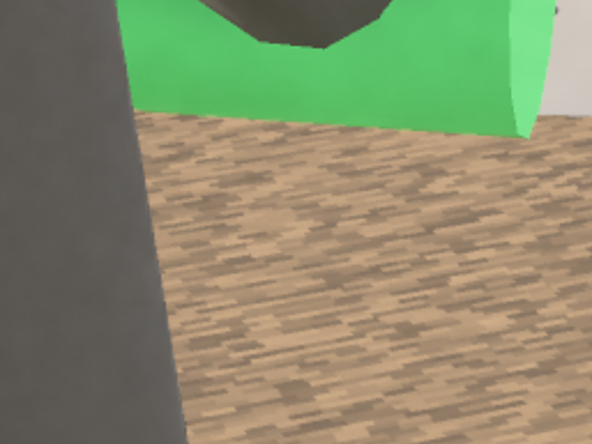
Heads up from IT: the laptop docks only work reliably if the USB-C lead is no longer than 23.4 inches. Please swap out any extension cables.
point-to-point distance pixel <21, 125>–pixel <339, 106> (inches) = 8.4
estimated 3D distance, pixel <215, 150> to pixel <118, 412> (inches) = 125.8
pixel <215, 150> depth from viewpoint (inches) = 145.7
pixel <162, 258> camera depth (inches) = 134.5
